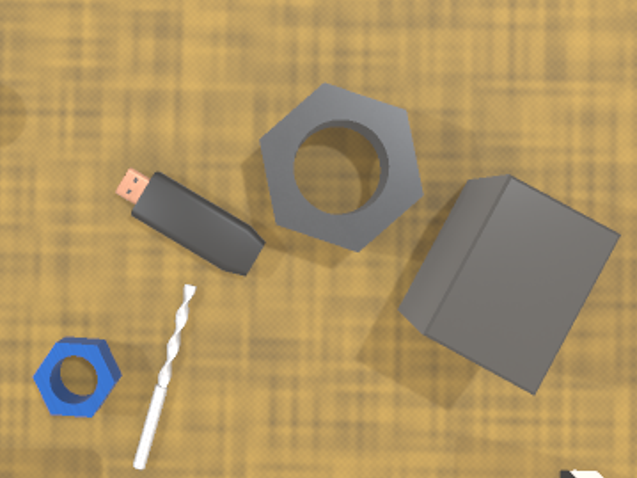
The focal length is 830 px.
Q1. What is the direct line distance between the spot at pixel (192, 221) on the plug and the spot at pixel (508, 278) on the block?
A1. 85 mm

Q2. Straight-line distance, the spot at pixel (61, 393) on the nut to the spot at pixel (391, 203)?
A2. 103 mm

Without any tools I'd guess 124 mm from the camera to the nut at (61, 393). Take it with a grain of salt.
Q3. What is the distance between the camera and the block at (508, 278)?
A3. 191 mm

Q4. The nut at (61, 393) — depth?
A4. 227 mm

